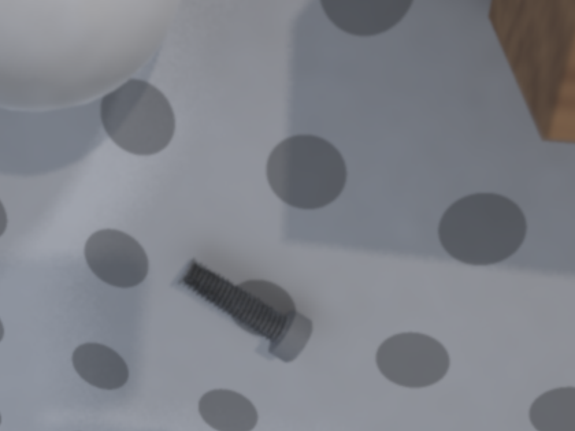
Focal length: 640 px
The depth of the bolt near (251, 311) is 0.192 metres.
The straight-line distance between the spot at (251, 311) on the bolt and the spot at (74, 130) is 0.075 metres.
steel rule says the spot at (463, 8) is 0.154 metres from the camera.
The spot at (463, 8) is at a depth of 0.154 metres.
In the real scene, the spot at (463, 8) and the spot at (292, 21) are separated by 0.04 metres, point to point.
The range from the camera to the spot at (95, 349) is 0.226 metres.
